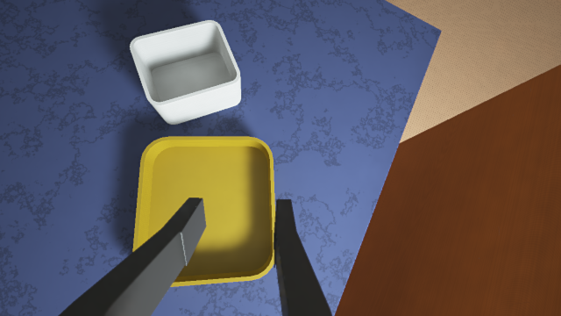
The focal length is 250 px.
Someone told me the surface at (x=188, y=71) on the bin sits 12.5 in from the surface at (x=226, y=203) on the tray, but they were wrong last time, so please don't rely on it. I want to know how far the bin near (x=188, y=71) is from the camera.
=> About 18.5 in.
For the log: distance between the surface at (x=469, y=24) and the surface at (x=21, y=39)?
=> About 80 in apart.
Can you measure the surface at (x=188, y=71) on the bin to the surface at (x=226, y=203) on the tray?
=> Around 10.1 in, point to point.
